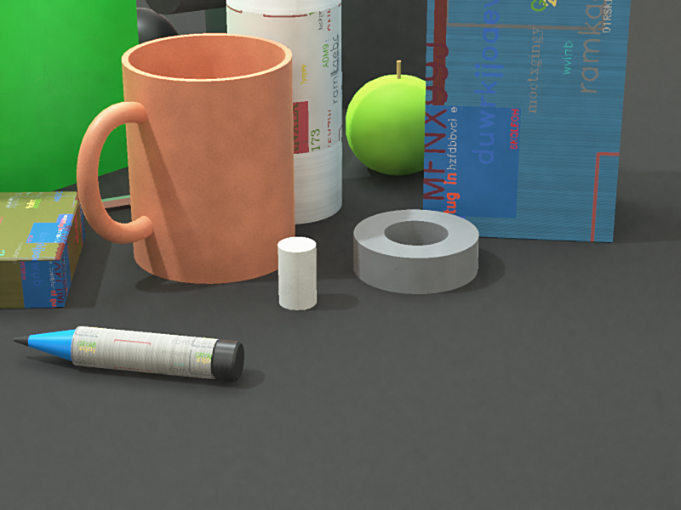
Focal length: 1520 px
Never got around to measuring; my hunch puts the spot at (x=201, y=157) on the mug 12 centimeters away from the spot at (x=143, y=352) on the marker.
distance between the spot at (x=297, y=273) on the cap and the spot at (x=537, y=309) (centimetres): 11.5
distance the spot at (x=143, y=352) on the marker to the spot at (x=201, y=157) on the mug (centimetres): 11.3
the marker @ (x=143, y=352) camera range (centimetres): 65.2
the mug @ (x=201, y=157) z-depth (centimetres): 72
